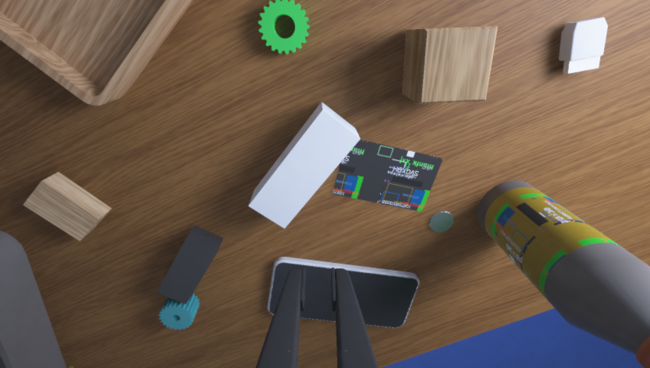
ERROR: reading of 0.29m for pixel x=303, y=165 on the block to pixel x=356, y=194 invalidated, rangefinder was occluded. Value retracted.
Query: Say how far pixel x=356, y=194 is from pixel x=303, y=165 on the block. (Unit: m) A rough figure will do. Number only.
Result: 0.07
